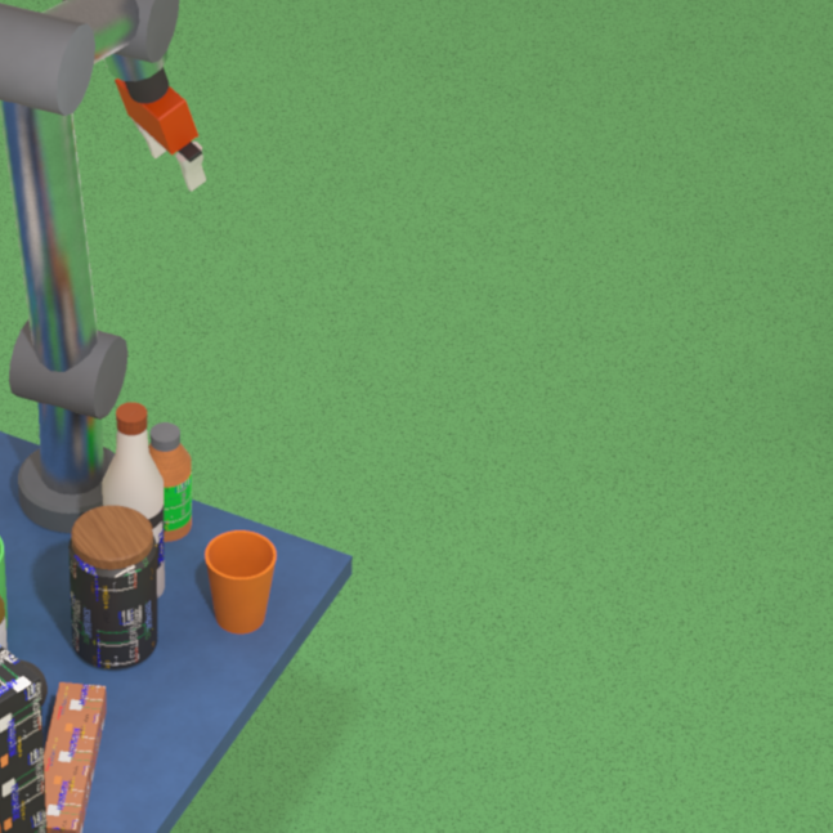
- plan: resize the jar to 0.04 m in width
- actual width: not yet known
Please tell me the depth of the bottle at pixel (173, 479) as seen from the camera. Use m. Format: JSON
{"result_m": 3.34}
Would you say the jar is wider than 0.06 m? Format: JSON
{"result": true}
